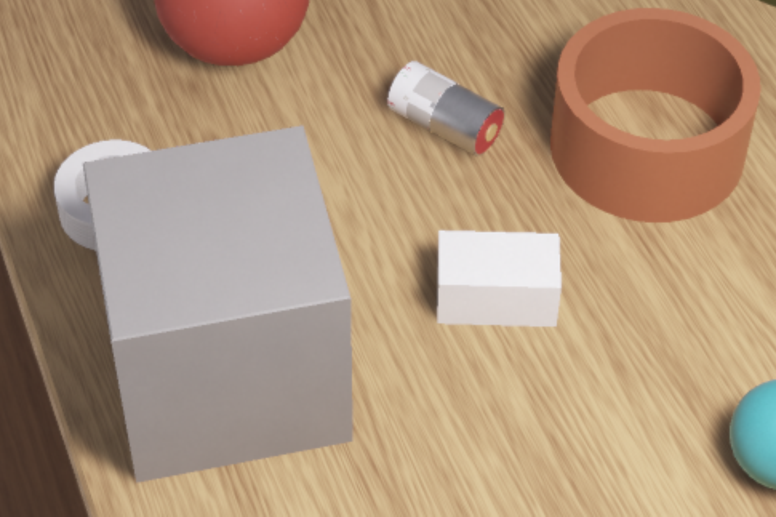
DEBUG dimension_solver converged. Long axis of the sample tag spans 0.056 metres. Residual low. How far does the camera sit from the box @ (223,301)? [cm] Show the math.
Physical size: about 13.2 cm
Edge pixels: (200, 142), (254, 459)
Size in the image = sqrt((254 - 200)^2 + (459 - 142)^2) = 322 px
Focal length: about 1840 px
Distance = focal length * physical size / size in the image = 1840 * 13.2 / 322 = 75.4 cm
